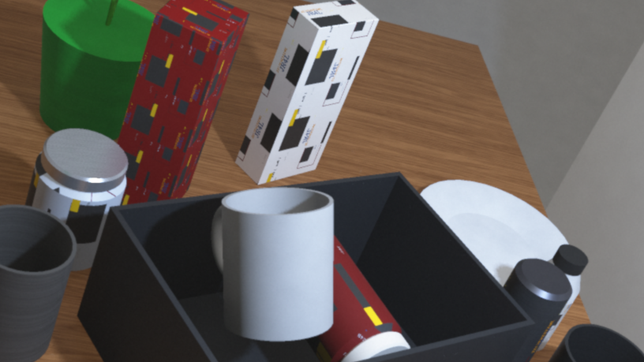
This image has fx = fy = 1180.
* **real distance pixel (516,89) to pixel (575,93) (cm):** 19.5
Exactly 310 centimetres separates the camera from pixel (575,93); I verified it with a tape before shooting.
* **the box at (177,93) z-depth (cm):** 103.1
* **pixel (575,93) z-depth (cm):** 310
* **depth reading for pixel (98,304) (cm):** 94.5
